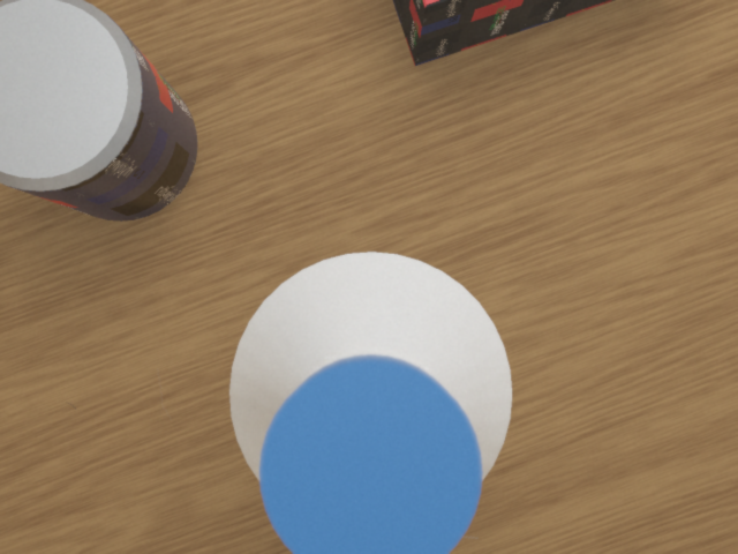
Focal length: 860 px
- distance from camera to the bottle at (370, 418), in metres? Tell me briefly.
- That's 0.115 m.
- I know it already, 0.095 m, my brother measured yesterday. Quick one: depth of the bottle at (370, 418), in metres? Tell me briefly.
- 0.095 m, going by the figure you gave.
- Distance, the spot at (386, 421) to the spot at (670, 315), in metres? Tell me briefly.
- It comes to 0.275 m.
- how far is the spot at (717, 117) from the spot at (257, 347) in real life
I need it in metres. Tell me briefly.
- It comes to 0.249 m.
